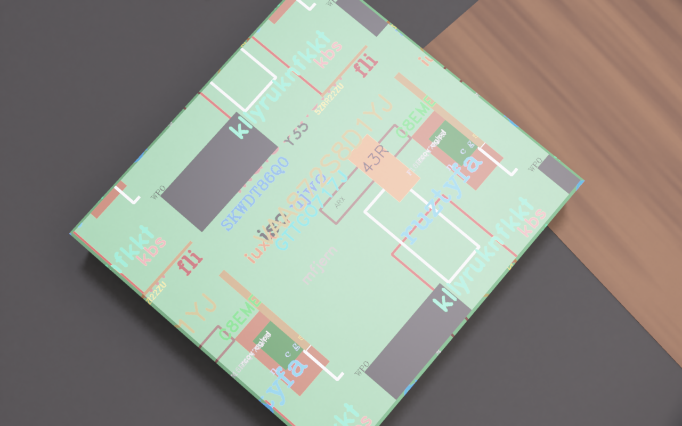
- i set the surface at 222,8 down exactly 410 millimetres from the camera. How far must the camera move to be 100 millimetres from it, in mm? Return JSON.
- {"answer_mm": 310}
